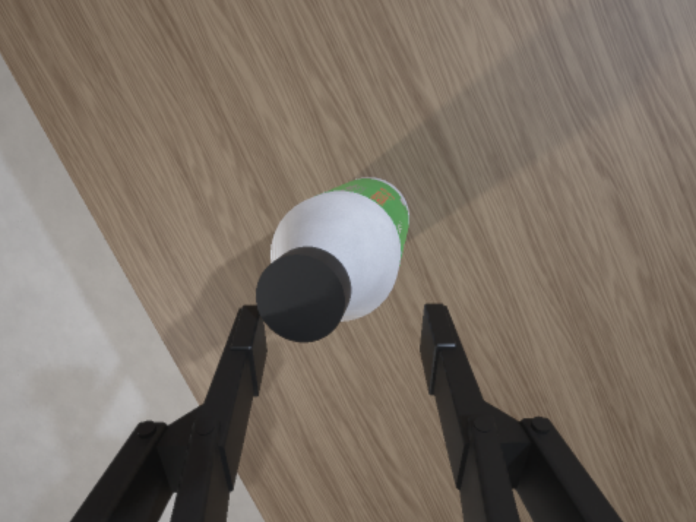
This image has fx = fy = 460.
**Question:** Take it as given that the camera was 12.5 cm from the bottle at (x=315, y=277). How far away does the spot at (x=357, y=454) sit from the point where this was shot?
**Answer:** roughly 31.5 cm

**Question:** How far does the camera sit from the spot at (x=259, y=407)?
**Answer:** roughly 31.9 cm

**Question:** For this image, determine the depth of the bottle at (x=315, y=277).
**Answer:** 12.5 cm

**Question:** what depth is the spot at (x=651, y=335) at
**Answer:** roughly 26.6 cm

